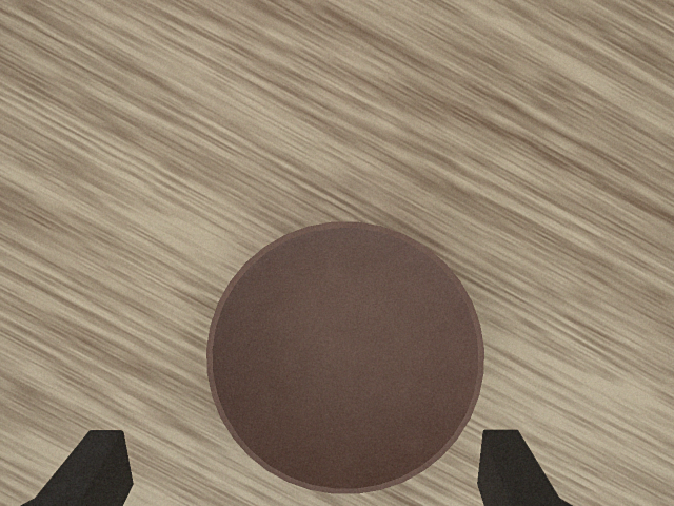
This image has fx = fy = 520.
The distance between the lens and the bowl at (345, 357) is 11.8 inches.
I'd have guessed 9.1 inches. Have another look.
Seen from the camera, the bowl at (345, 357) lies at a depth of 11.8 inches.
